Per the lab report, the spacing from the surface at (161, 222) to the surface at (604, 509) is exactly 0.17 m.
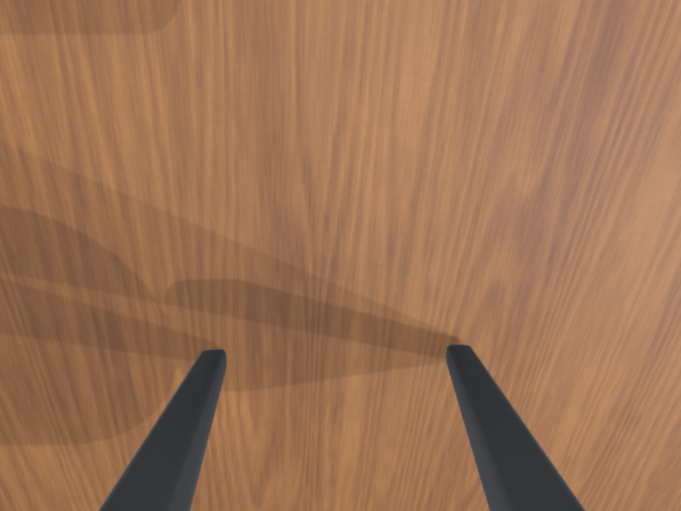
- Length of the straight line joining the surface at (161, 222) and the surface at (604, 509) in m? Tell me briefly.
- 0.17 metres
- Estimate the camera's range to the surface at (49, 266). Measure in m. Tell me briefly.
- 0.111 metres.
